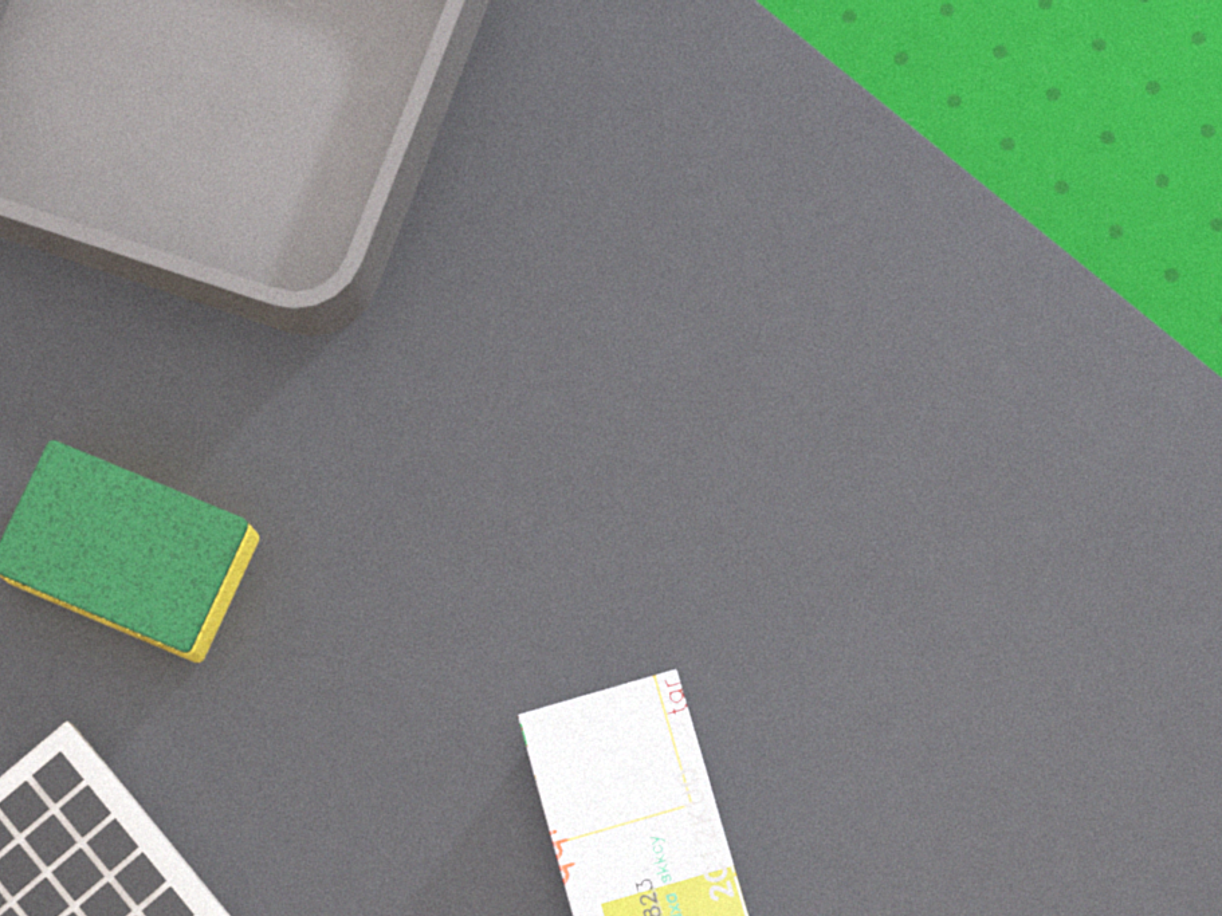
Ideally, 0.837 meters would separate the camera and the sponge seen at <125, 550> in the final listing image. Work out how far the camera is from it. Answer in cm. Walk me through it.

Actual size ~ 6.4 cm
Edge pixels: (95, 618), (153, 481)
Apparent size = sqrt((153 - 95)**2 + (618 - 481)**2) = 149 px
Focal length ~ 2540 px
Distance from the camera = focal length * actual size / apparent size = 2540 * 6.4 / 149 = 109.1 cm
